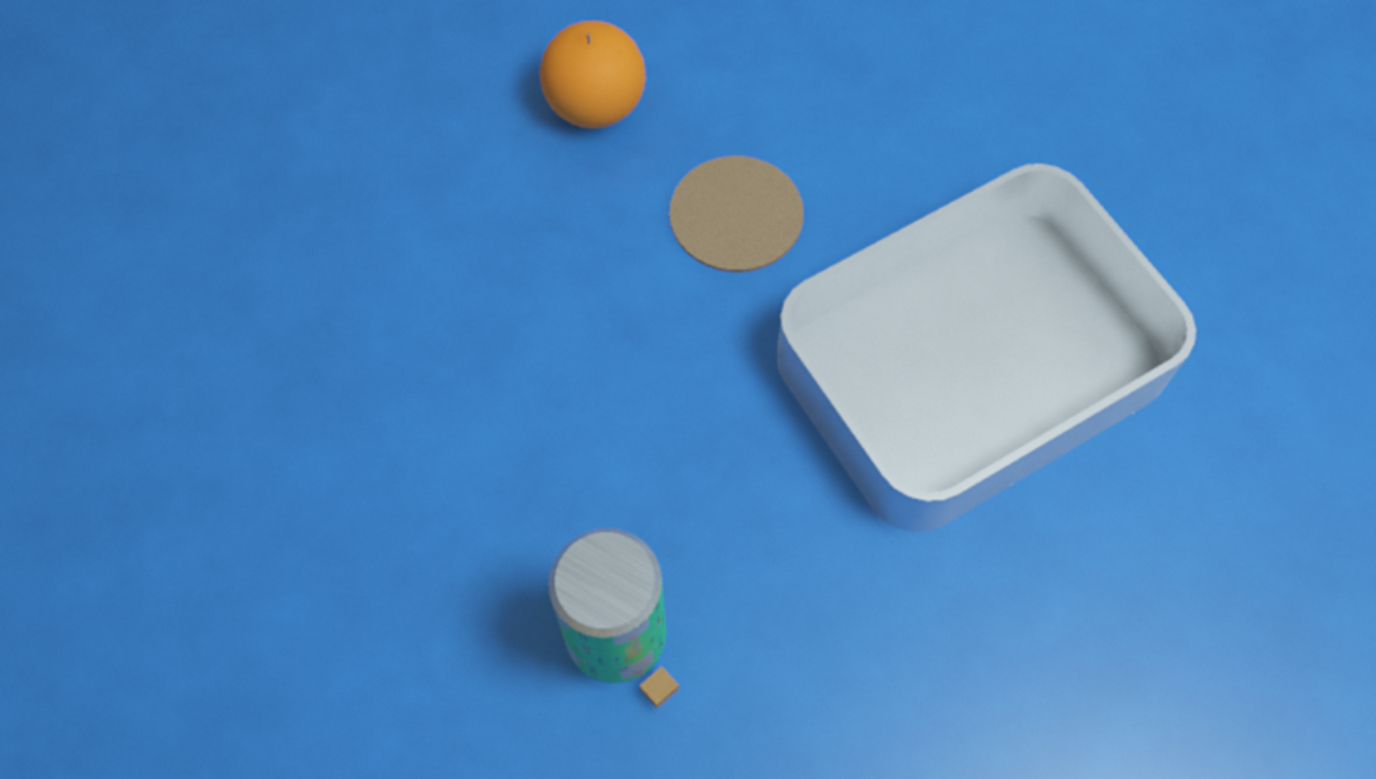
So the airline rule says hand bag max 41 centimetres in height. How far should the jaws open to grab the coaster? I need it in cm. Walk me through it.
Distance from the camera ≈ 104.1 cm
Endpoints: (670, 214), (802, 214)
Span in pixels = 802 − 670 = 132 px
Focal length ≈ 1370 px
Real span = distance from the camera × span in pixels / focal length = 104.1 × 132 / 1370 = 10.0 cm
